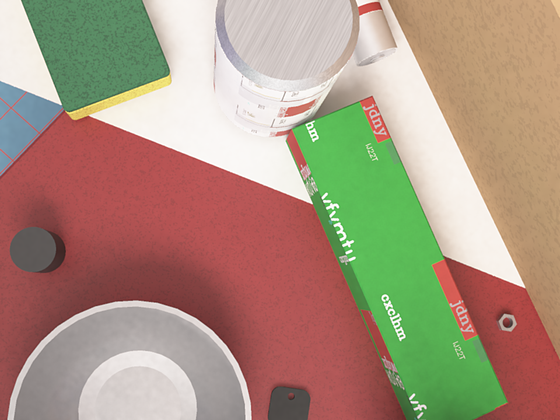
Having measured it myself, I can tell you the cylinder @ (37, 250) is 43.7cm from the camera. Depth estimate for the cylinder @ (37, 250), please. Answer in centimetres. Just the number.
43.7
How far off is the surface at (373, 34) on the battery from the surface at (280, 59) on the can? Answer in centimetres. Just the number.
12.2
